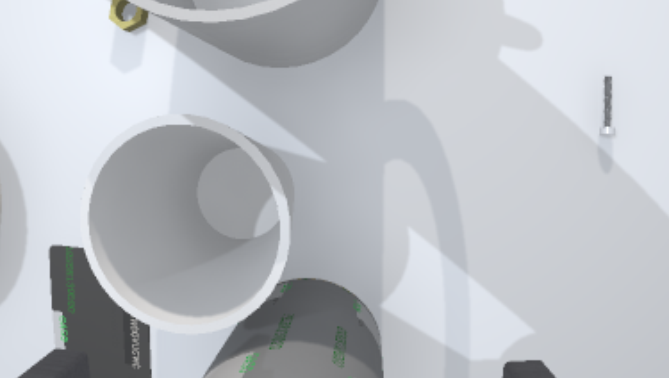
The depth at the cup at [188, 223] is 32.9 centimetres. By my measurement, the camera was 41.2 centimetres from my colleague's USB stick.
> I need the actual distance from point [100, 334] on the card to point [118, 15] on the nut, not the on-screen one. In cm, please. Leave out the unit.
21.2
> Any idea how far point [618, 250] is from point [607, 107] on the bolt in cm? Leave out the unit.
9.3
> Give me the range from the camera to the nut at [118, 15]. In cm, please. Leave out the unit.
34.1
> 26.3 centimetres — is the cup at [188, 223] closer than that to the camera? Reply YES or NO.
NO.
